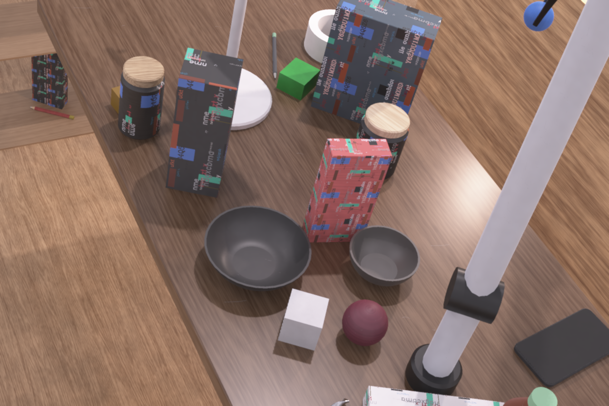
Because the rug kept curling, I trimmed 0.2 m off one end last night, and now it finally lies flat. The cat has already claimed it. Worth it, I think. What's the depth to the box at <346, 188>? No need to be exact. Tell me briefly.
The camera is 1.3 m from the box at <346, 188>.

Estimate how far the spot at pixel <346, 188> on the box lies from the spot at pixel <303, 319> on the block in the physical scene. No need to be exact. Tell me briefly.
About 0.2 m.

